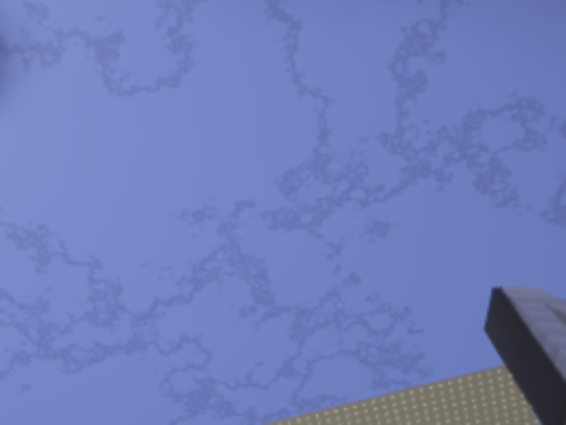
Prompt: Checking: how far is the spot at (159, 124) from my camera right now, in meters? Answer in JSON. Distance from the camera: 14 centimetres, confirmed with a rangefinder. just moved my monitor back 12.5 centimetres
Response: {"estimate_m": 0.14}

